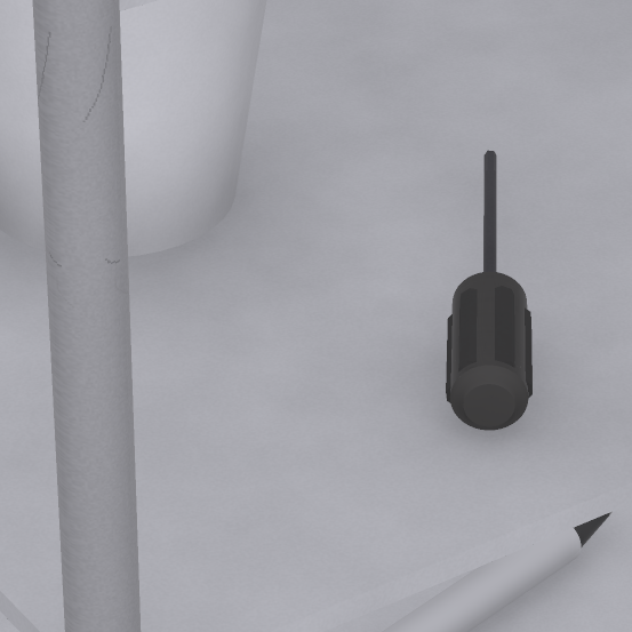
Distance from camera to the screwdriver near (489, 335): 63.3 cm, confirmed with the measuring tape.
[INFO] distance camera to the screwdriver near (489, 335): 63.3 cm
